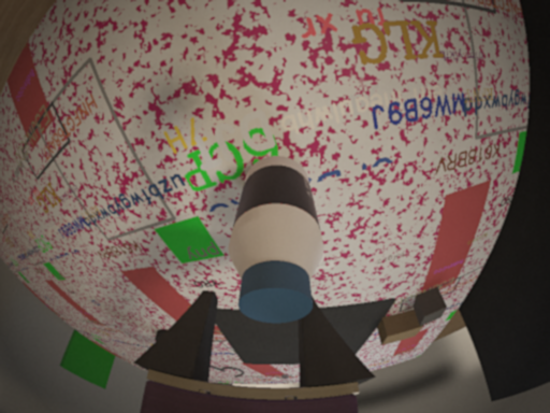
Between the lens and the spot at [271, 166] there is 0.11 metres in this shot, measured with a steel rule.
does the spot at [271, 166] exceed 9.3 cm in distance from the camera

yes

